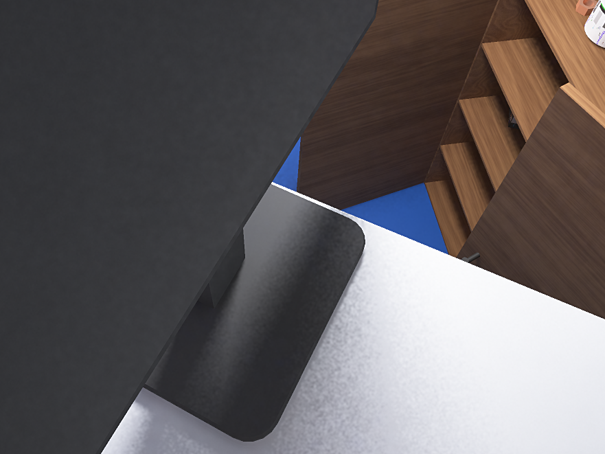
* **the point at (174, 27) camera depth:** 0.231 m
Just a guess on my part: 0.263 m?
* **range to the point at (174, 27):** 0.231 m
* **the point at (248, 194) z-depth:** 0.42 m
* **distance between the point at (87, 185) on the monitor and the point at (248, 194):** 0.204 m
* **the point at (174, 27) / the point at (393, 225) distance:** 1.276 m
